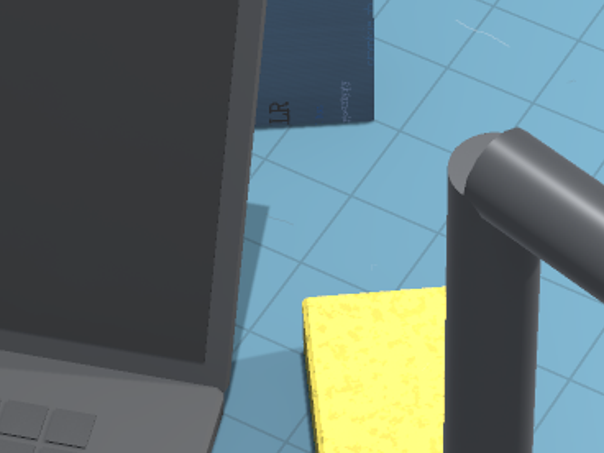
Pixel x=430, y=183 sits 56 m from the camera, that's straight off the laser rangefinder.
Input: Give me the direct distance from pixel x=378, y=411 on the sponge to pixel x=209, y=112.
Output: The distance is about 0.13 m.
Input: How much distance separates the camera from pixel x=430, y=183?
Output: Roughly 1.66 m. The 56 m figure must have the wrong number or unit.
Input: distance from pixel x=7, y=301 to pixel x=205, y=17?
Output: They're about 0.14 m apart.
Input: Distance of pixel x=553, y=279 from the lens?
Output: Its depth is about 1.63 m.
